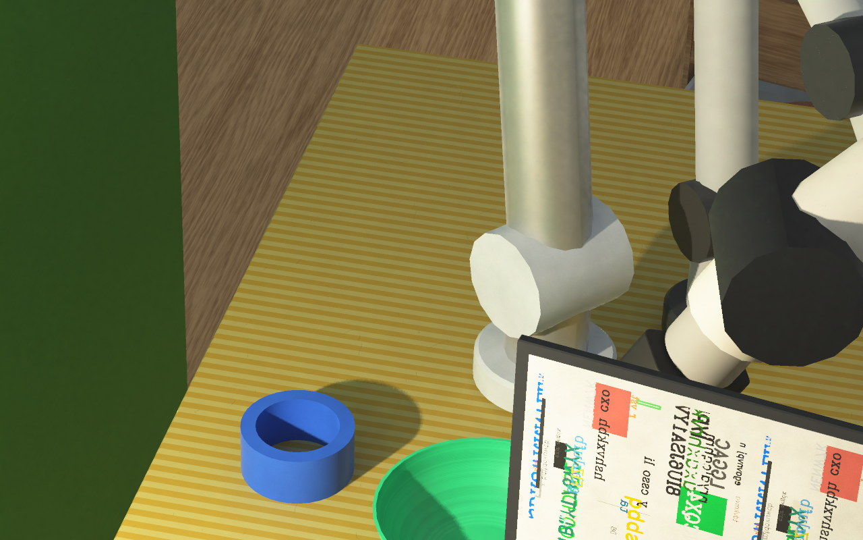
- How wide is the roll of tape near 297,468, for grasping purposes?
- 10 cm
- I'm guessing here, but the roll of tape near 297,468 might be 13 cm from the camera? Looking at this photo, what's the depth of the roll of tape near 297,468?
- 221 cm
